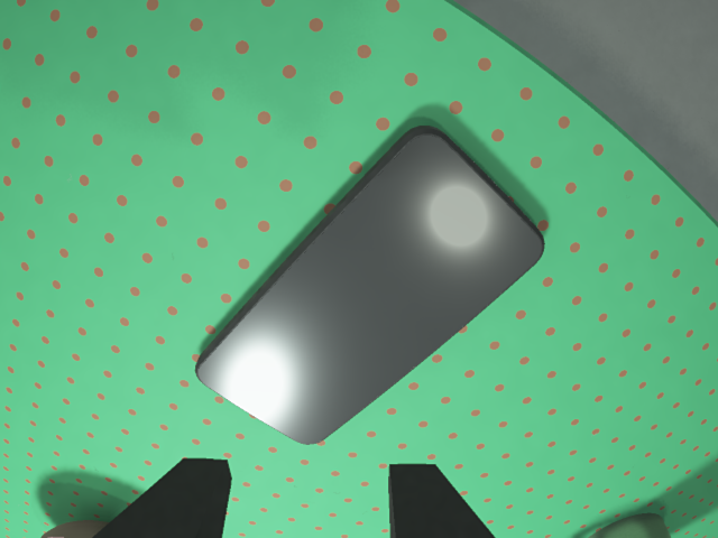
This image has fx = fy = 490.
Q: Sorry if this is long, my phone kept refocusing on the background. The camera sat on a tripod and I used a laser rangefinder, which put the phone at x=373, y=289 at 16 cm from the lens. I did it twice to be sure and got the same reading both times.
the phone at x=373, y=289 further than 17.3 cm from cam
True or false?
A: false
